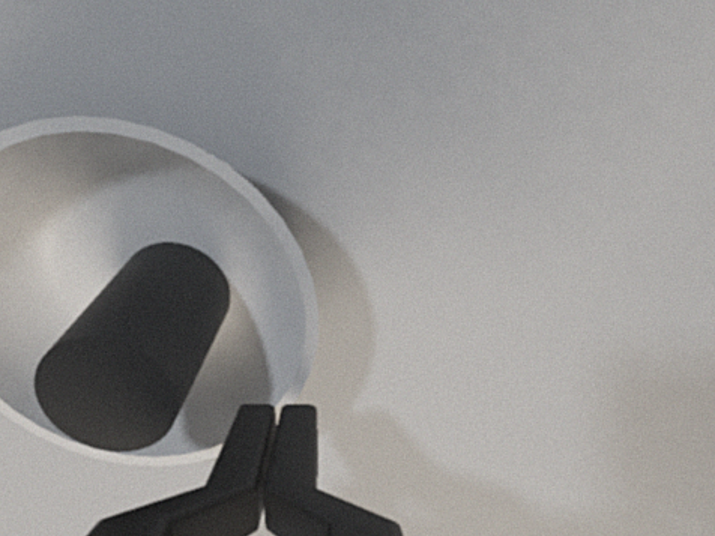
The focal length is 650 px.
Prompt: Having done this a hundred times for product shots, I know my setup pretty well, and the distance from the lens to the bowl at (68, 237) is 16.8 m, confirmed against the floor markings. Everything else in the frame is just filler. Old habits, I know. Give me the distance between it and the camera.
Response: About 16.8 cm, going by the photo. Is 16.8 m a typo?

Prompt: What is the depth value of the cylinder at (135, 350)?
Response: 12.7 cm.

